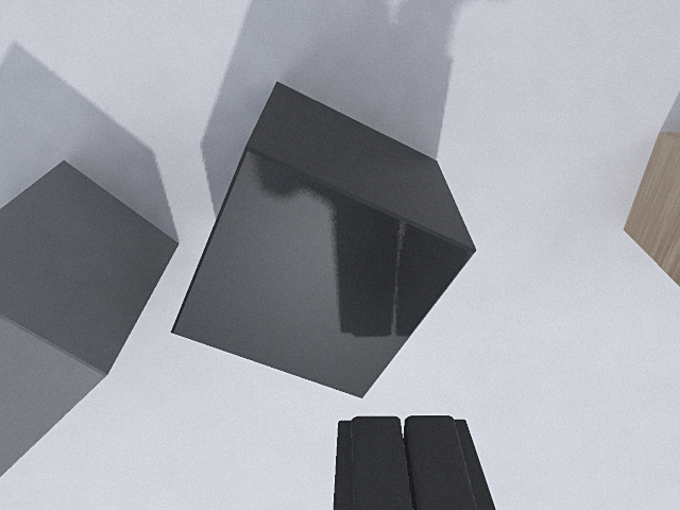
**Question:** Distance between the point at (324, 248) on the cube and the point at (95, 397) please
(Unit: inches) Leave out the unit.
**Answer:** 5.8

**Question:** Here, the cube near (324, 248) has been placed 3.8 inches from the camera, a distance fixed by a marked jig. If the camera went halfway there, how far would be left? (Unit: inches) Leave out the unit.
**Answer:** 1.9

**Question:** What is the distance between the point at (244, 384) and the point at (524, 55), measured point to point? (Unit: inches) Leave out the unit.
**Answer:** 5.9

